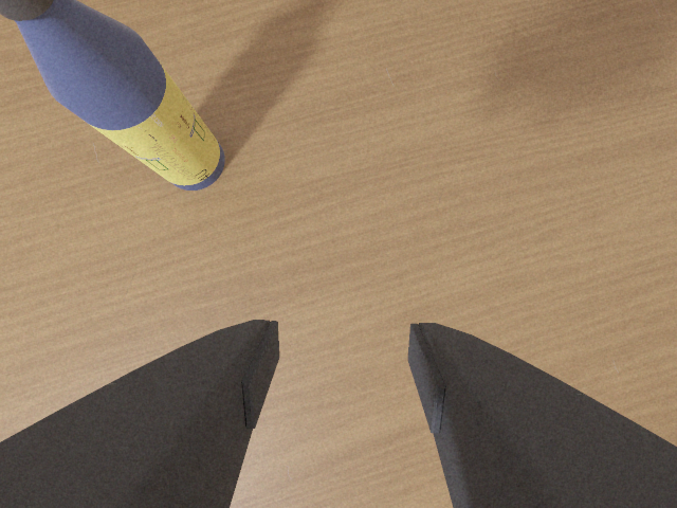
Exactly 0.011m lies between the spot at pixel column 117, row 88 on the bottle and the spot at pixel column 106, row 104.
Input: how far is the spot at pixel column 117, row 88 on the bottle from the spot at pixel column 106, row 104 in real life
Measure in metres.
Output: Based on your figure, 0.011m.
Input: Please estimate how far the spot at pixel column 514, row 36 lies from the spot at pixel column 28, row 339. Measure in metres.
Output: 0.542m
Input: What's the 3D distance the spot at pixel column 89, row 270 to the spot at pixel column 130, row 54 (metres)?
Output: Straight line: 0.199m.
